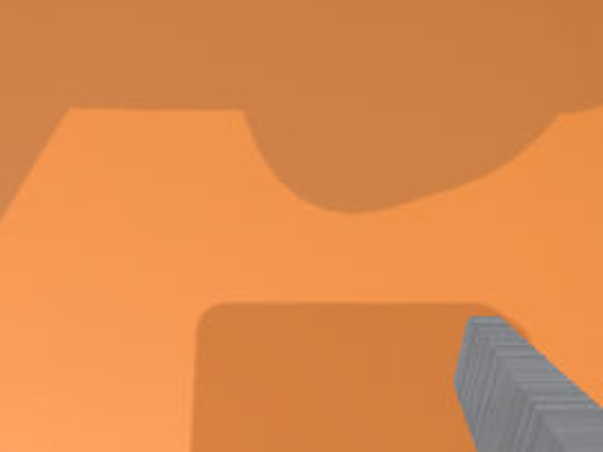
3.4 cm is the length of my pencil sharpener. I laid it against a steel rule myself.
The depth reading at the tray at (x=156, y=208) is 18.4 cm.
